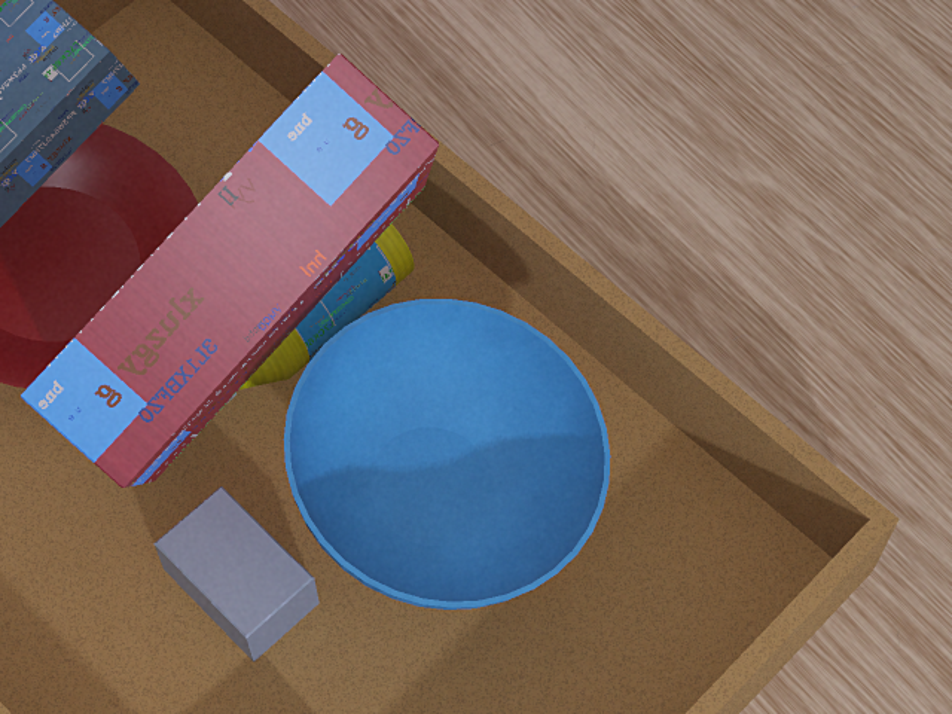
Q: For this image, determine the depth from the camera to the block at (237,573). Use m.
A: around 1.024 metres
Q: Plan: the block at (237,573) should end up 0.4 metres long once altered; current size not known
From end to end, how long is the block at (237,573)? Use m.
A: around 0.082 metres
